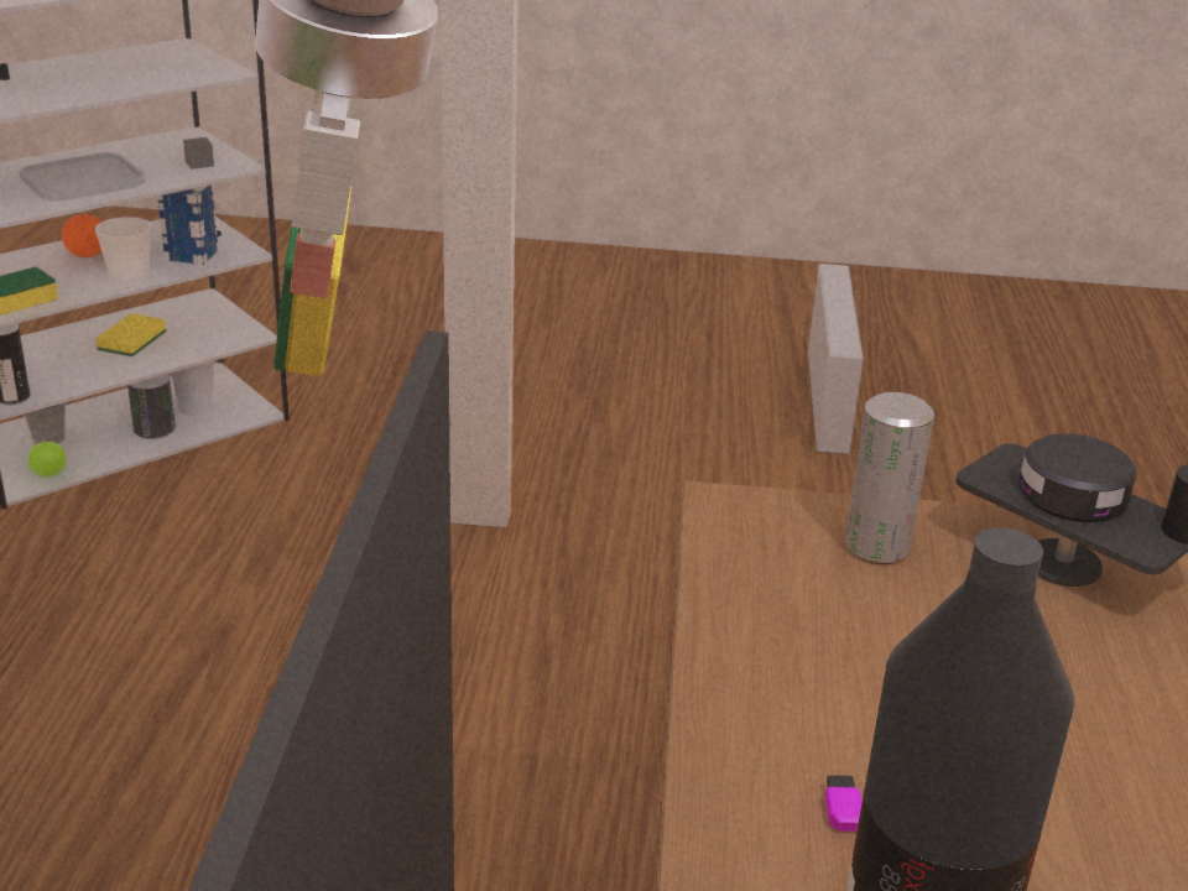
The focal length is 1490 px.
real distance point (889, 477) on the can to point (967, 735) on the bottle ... 50 centimetres
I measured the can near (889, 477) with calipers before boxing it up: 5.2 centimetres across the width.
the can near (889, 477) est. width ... 5.2 centimetres
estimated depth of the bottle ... 67.5 centimetres
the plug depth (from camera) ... 95.2 centimetres
